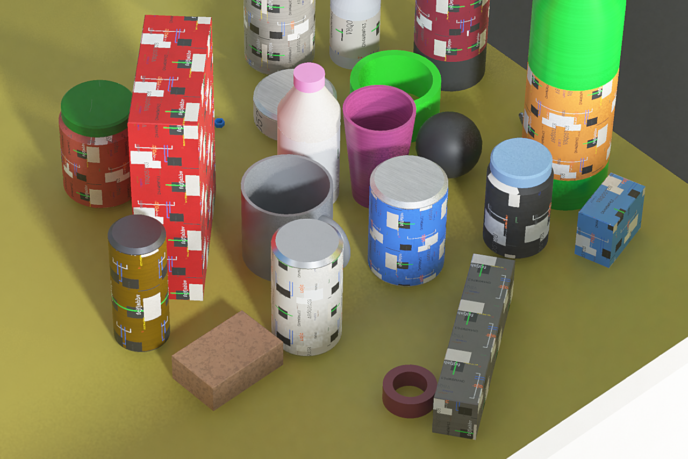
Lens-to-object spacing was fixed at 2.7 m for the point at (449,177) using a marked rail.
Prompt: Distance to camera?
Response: 2.7 m

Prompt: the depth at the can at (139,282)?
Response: About 2.47 m

